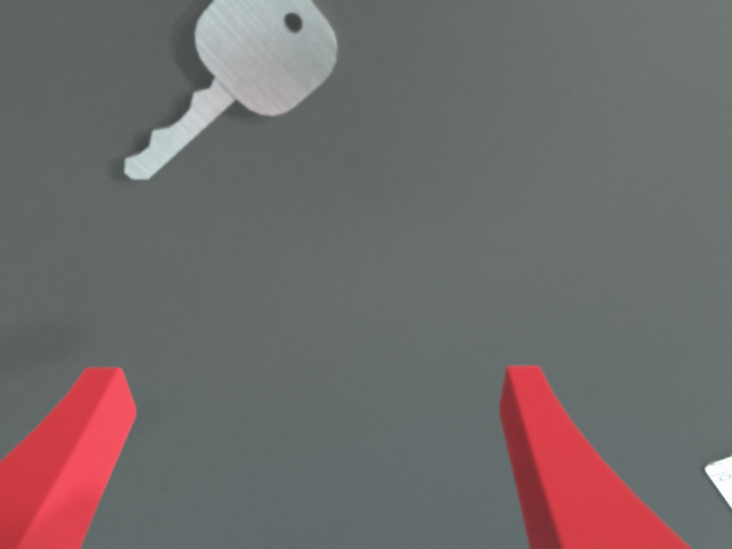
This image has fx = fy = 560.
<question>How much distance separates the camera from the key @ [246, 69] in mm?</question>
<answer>119 mm.</answer>
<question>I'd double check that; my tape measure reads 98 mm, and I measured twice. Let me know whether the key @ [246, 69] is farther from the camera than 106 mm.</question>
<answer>No.</answer>
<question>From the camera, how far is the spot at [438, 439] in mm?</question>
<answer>162 mm.</answer>
